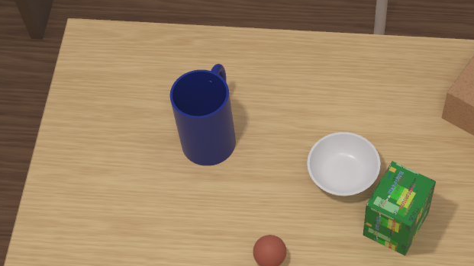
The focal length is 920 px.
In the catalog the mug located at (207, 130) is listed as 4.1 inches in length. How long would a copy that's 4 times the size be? 16.4 inches.
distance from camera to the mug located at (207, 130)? 36 inches.
